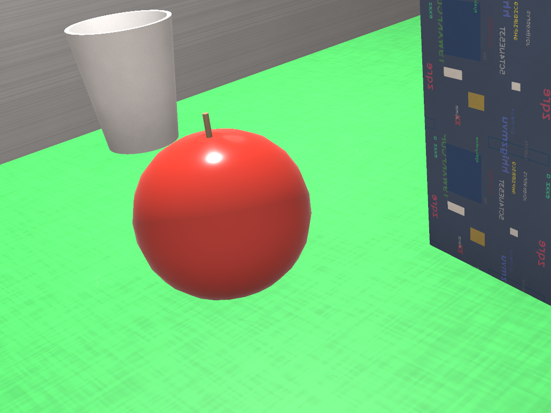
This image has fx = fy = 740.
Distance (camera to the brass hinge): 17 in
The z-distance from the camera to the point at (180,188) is 11.2 in.
